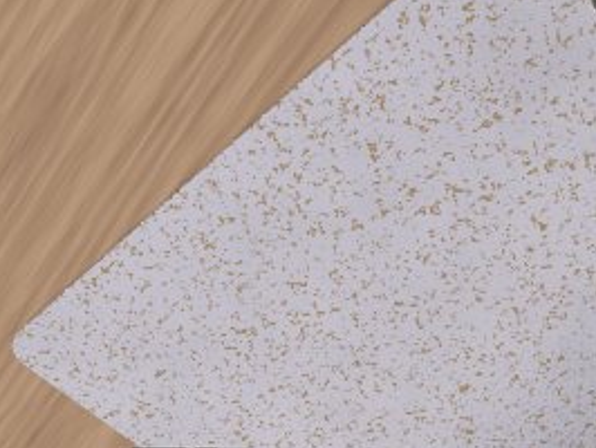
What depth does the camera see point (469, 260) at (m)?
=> About 0.279 m
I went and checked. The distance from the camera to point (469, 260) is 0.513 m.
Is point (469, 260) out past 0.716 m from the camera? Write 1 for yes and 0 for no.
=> 0
